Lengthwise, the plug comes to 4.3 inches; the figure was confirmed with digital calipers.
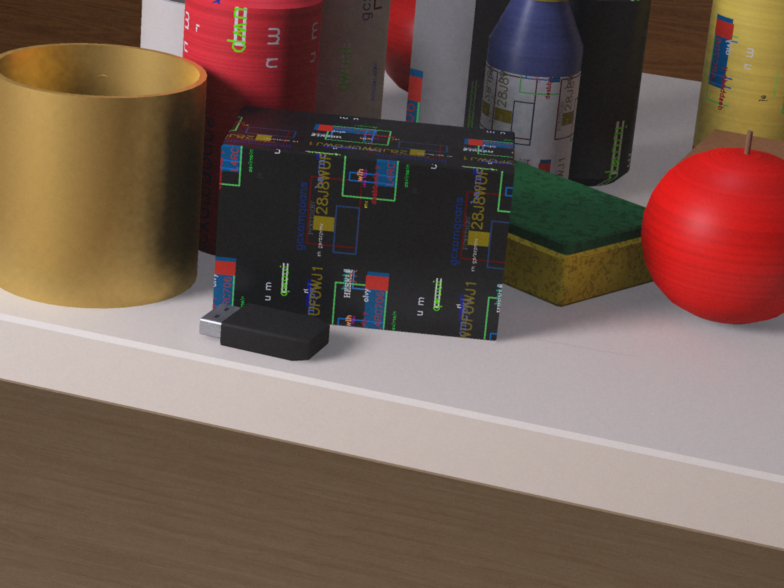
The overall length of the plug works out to 4.3 inches.
